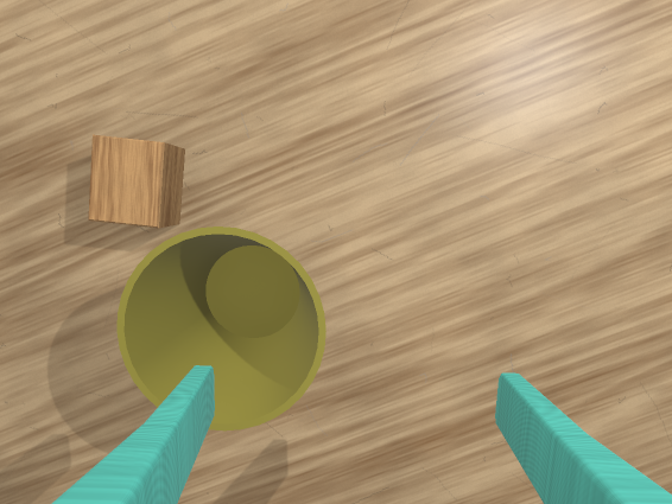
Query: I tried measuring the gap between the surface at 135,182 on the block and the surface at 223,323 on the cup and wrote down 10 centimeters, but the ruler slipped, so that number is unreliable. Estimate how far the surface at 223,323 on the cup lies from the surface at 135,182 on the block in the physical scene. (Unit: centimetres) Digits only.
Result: 9.3
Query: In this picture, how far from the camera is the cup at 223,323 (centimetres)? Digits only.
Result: 28.8
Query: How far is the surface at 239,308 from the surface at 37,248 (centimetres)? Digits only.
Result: 12.2
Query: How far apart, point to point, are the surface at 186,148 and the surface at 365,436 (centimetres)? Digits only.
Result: 19.8
